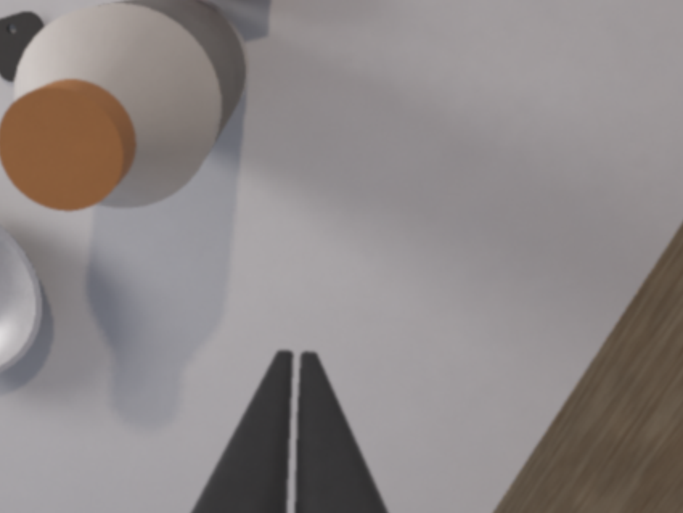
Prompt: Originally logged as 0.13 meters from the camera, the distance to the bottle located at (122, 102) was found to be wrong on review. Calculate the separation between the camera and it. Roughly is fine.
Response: The bottle located at (122, 102) sits about 0.18 meters away.

